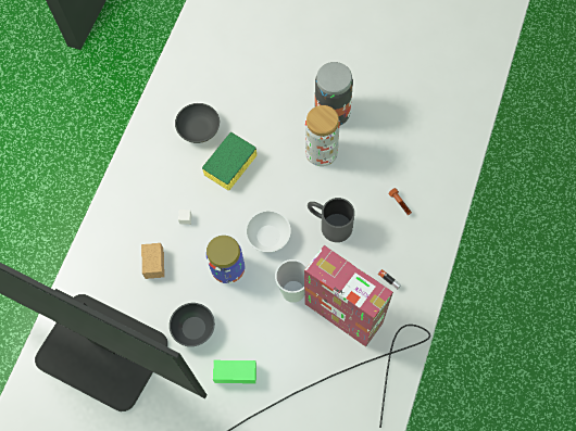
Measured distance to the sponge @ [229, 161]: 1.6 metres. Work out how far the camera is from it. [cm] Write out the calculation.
Depth ~ 160.0 cm (as stated)
There's nothing to calculate: the depth is 160.0 cm.
